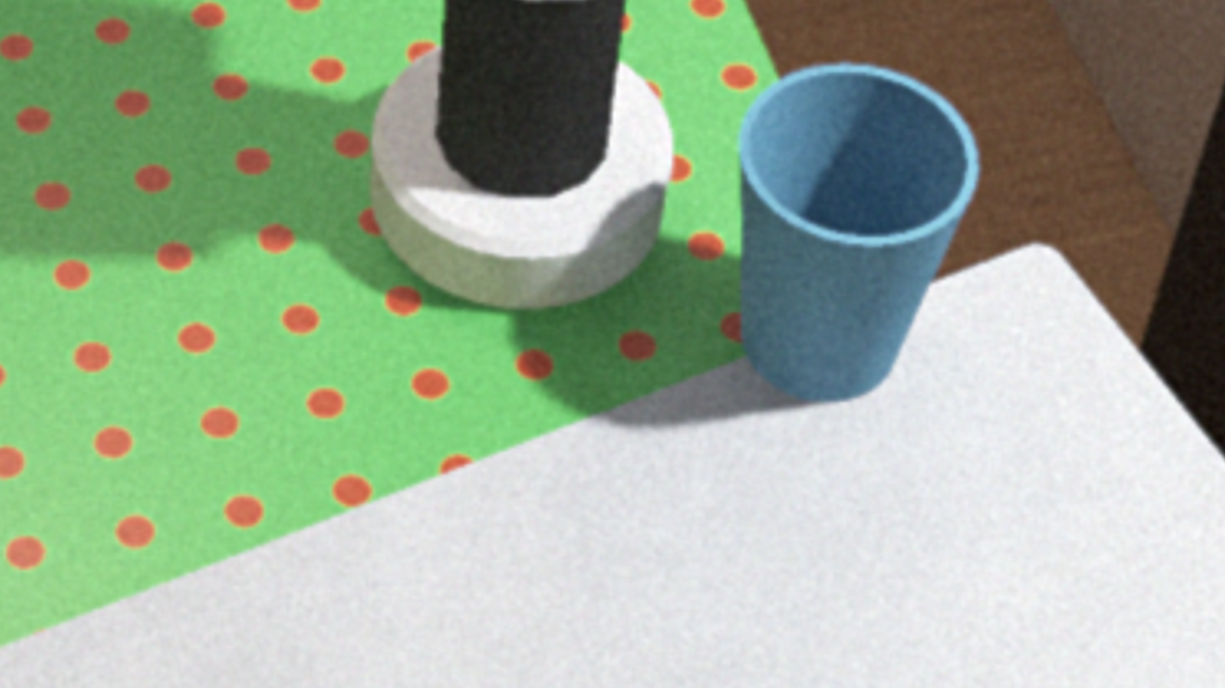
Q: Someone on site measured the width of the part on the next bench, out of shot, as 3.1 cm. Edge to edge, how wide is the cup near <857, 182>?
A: Around 6.4 cm
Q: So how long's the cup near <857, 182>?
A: Around 10.9 cm
